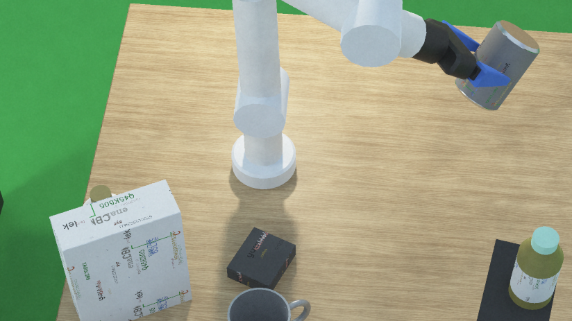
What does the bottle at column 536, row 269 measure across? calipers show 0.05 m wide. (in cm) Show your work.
Real span = 5.0 cm (your figure)
So the width is 5.0 cm.
